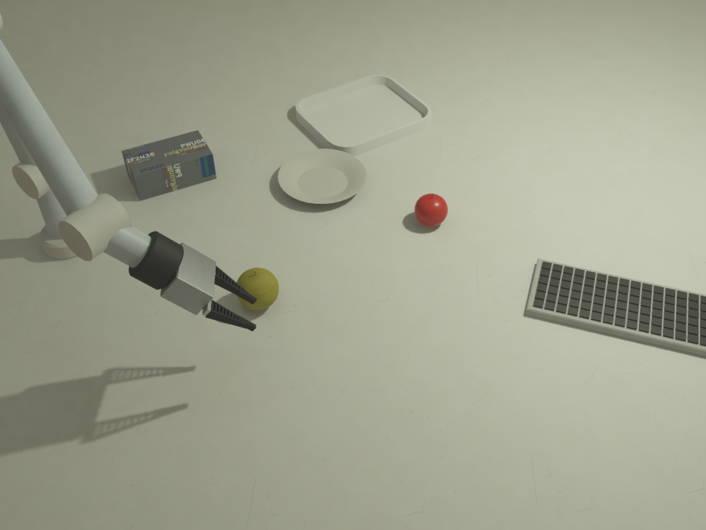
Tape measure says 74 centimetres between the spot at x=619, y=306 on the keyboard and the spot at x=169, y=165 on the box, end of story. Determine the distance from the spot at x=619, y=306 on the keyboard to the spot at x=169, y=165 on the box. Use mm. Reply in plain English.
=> A straight line from the spot at x=619, y=306 on the keyboard to the spot at x=169, y=165 on the box would be 740 millimeters long.
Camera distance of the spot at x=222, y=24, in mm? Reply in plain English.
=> The distance between the lens and the spot at x=222, y=24 is 1727 millimeters.
